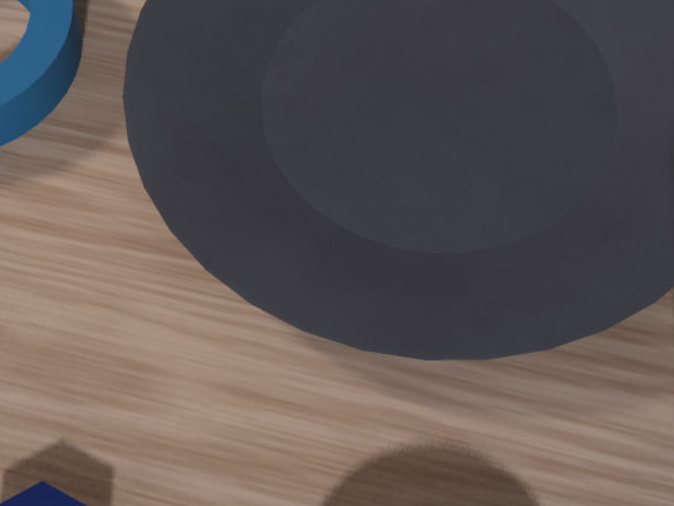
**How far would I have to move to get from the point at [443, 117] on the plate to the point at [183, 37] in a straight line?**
11.3 cm

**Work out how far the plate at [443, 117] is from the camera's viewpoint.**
55 cm

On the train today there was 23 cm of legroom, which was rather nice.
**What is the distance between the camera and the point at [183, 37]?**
55.7 cm

